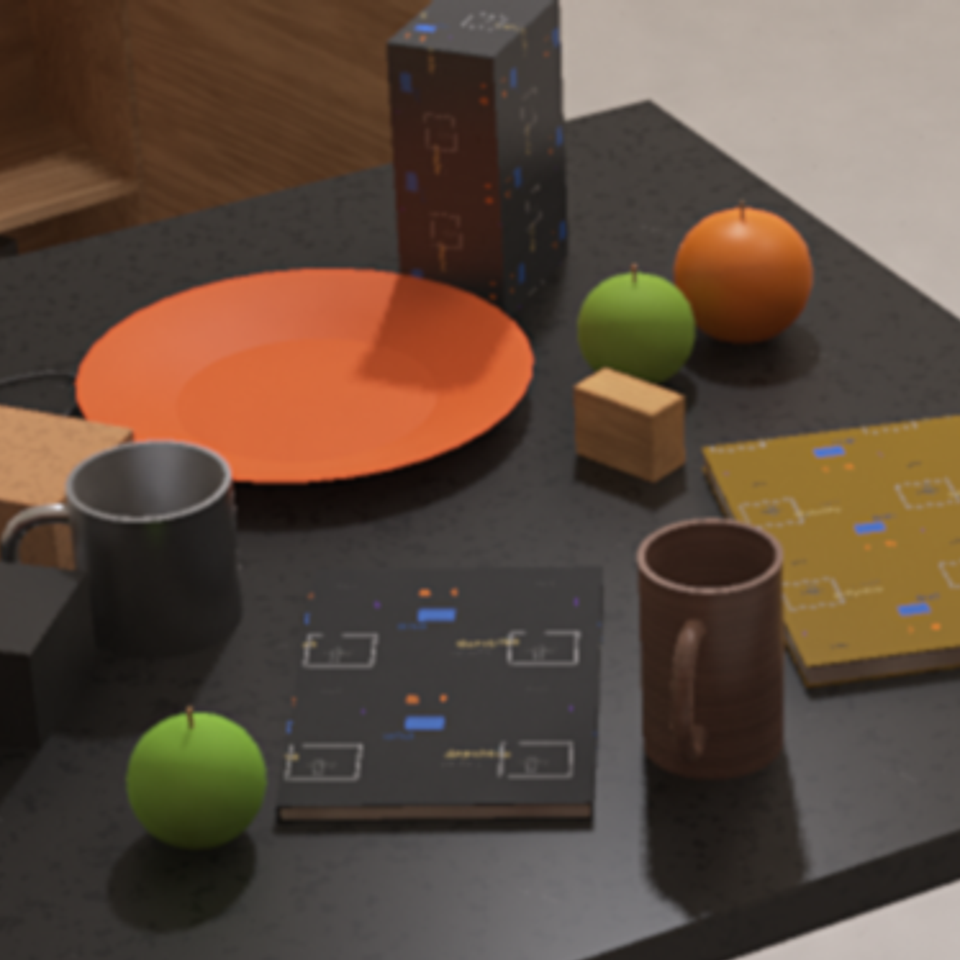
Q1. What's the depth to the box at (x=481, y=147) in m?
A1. The box at (x=481, y=147) sits about 2.27 m away.

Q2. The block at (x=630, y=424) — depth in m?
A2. It's about 2.15 m away.

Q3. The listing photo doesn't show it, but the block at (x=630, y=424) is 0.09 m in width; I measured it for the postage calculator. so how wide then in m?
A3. 0.09 m

